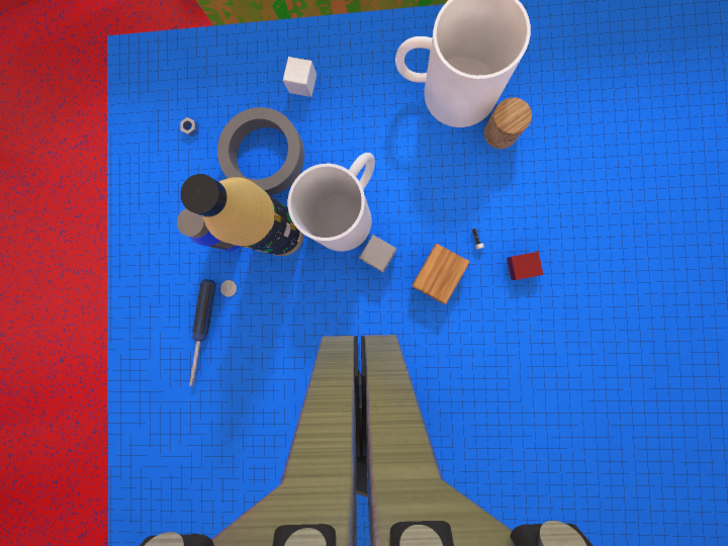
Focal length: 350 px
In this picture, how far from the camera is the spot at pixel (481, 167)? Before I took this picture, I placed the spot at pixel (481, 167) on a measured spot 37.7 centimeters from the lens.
37.7 centimeters
